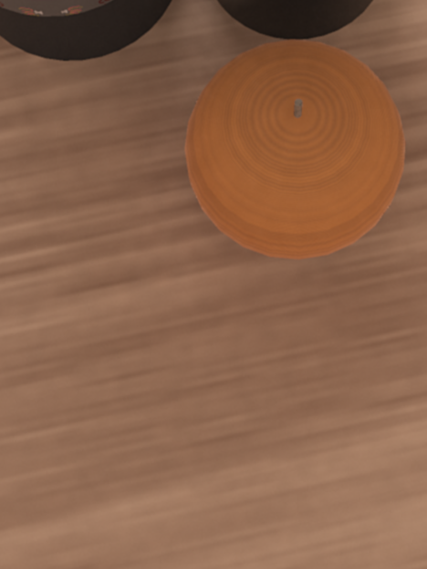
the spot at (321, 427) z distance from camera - 370mm
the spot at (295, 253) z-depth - 342mm
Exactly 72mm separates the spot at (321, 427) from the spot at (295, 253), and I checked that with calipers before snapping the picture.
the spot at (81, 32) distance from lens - 393mm
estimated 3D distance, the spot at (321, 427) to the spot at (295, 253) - 72mm
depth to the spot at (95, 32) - 395mm
